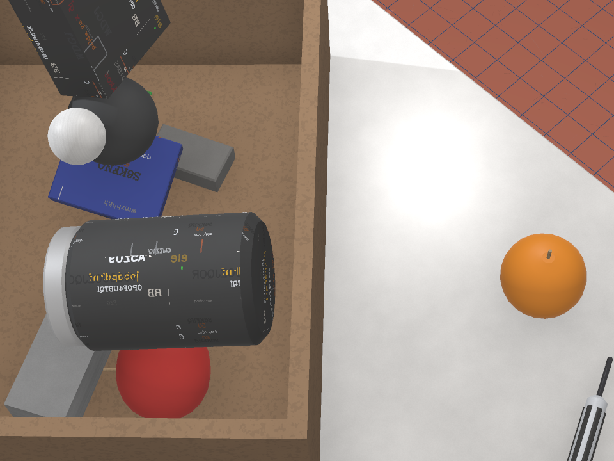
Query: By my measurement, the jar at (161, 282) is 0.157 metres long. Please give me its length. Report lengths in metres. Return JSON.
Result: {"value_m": 0.157}
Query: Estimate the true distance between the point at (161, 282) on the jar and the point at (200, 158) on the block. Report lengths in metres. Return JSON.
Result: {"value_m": 0.227}
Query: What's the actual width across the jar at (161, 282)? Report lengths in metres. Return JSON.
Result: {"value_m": 0.088}
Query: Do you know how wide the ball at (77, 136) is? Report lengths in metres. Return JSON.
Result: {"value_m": 0.04}
